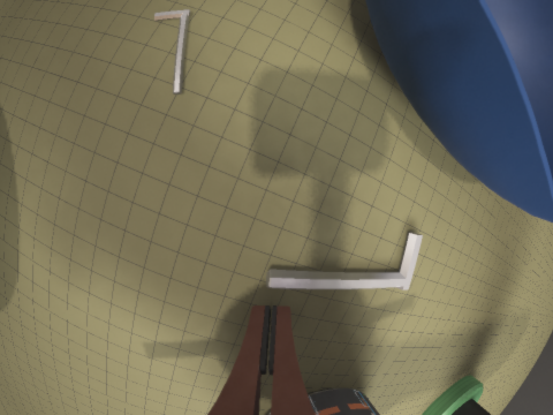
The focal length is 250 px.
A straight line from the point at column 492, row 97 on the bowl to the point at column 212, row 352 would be 12.8 centimetres long.
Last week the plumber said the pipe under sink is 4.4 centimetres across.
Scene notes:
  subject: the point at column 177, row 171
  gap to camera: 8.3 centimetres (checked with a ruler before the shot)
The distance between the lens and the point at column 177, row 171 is 8.3 centimetres.
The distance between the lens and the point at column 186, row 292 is 8.9 centimetres.
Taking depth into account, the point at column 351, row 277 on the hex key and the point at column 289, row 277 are 2.7 centimetres apart.
